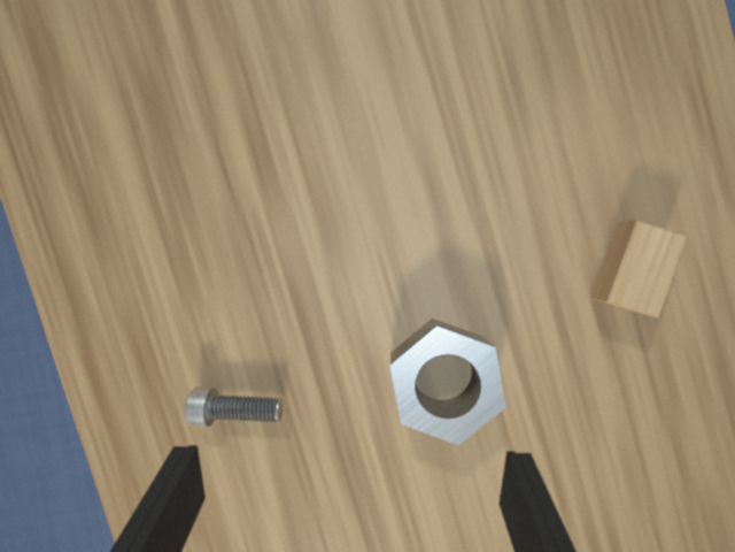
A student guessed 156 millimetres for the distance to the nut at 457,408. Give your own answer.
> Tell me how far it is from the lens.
About 168 millimetres.
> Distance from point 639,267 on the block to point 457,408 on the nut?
Approximately 84 millimetres.
